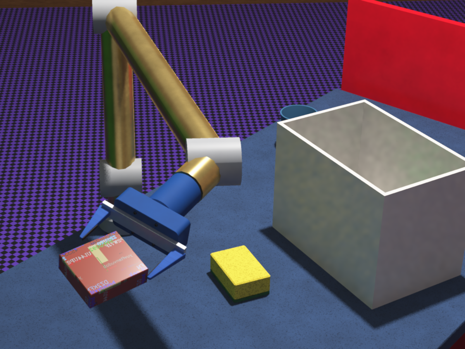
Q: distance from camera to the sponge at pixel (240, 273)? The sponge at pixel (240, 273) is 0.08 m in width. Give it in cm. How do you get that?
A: Physical size = 8.0 cm (given)
Opposite edges: (222, 287), (257, 260)
Apparent size = √((257 − 222)² + (287 − 260)²) = 44 px
Focal length ≈ 960 px
Depth = focal length × physical size / apparent size = 960 × 8.0 / 44 = 174.5 cm
